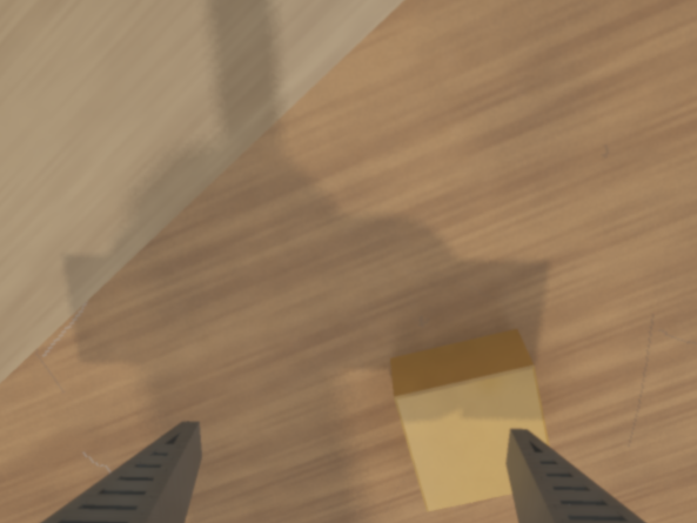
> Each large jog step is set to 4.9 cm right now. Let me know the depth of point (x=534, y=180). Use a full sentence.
Along the camera's viewing axis, point (x=534, y=180) is 18.4 cm out.
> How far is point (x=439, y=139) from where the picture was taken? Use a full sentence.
Measured from the camera, point (x=439, y=139) is 18 cm away.
